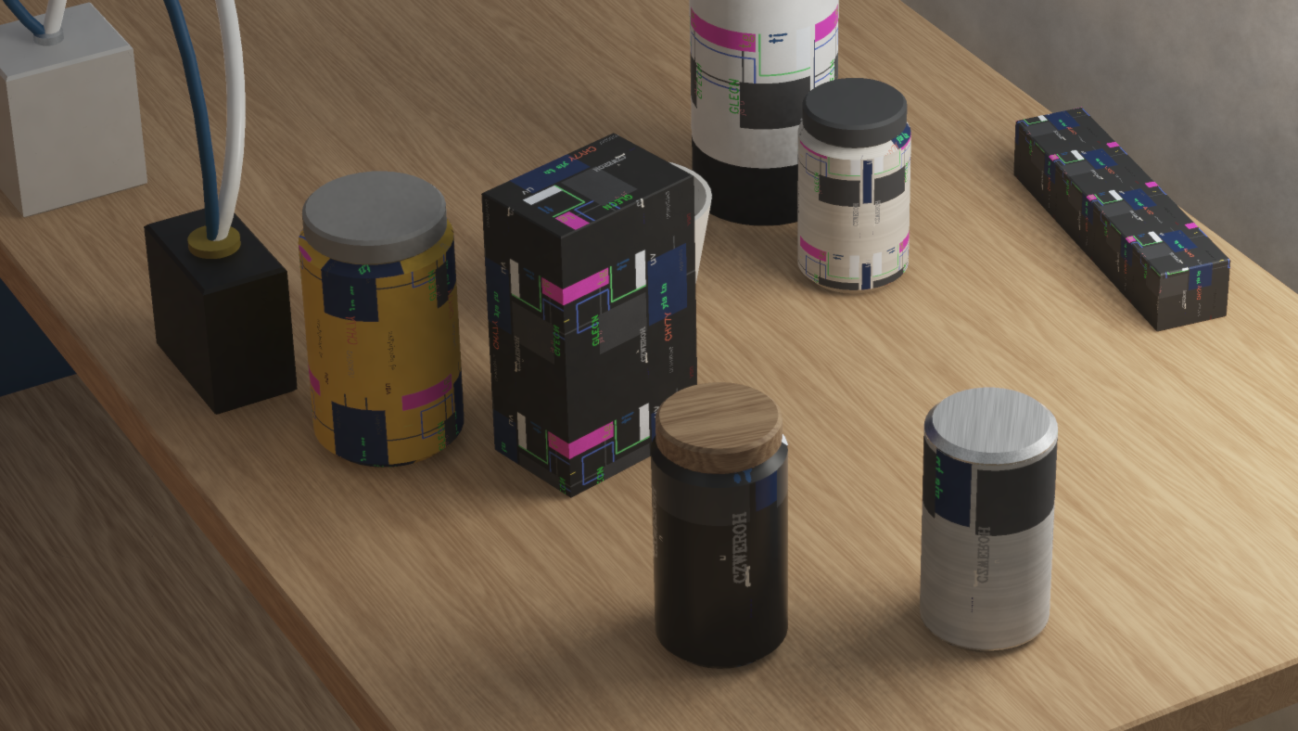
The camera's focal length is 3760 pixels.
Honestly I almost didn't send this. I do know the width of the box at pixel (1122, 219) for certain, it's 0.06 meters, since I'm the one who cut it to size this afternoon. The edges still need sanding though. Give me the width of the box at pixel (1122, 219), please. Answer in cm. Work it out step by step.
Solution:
Actual span = 6.0 cm (given)
No estimate is needed, so the answer is 6.0 cm.
